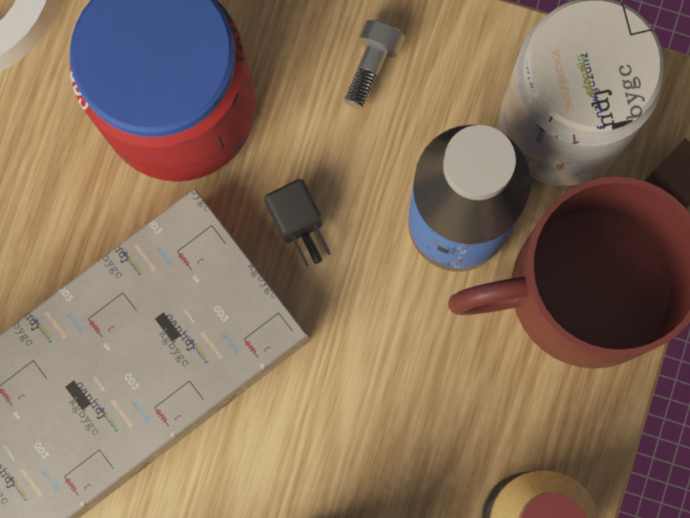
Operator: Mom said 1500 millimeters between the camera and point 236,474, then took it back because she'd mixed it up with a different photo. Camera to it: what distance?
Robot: 851 millimeters
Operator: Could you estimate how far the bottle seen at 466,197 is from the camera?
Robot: 709 millimeters
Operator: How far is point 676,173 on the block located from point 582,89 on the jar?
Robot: 122 millimeters
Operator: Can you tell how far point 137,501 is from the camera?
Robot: 850 millimeters
